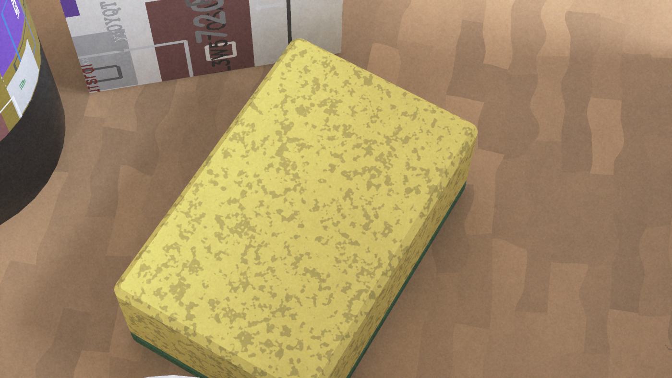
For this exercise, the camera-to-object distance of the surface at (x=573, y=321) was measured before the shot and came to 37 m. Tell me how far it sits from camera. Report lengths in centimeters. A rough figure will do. I think there's been a mix-up: it looks like 37 centimeters, not 37 m.
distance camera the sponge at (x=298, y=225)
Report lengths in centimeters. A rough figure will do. ~34 centimeters
